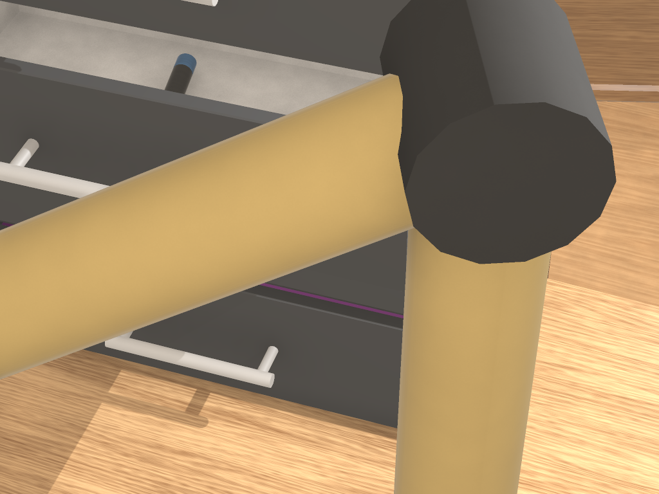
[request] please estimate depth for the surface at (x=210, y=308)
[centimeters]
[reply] 116
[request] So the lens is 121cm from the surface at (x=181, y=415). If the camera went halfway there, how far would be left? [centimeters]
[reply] 60.5
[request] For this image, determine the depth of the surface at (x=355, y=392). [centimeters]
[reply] 116.9
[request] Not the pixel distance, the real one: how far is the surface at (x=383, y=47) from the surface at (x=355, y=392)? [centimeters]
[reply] 51.8
